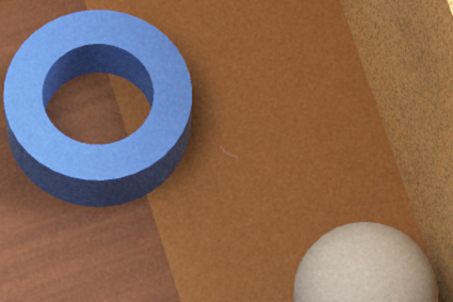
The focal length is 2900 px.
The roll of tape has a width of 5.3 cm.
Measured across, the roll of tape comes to 5.3 cm.
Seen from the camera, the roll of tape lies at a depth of 83.8 cm.
